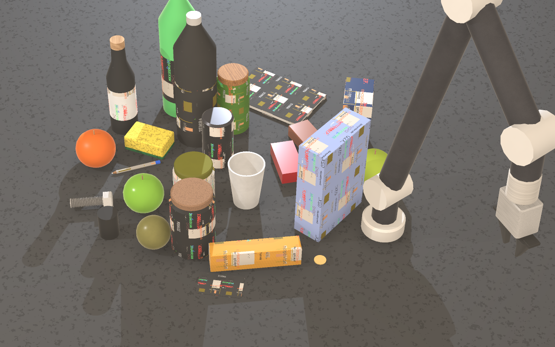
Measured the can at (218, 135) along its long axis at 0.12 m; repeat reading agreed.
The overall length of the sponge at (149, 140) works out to 0.09 m.
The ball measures 0.06 m across.
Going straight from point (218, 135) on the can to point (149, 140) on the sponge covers 0.15 m.
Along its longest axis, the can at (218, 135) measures 0.12 m.
